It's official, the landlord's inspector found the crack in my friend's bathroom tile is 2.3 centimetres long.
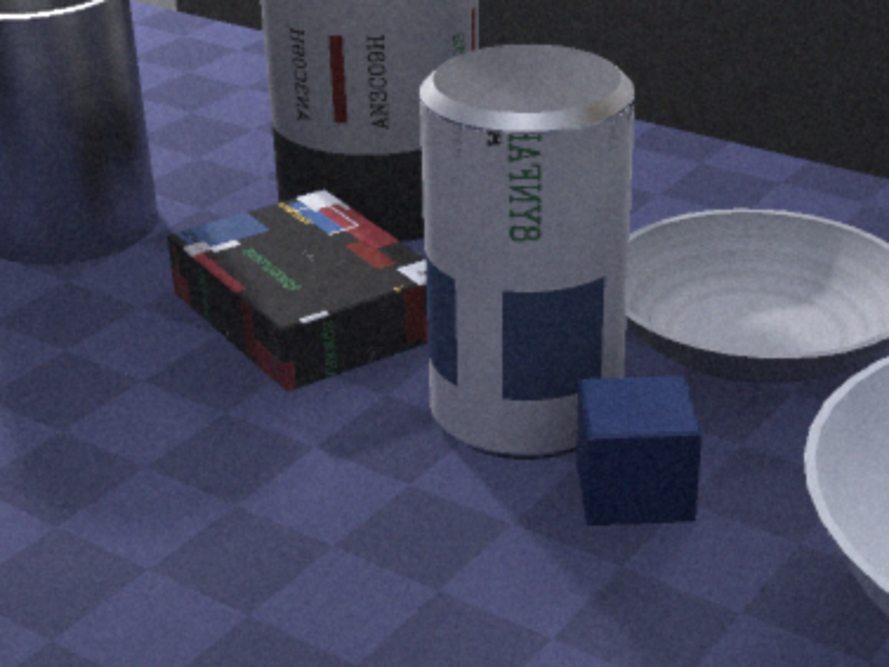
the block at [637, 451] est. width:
3.6 centimetres.
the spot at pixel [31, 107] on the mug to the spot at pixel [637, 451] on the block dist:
28.9 centimetres.
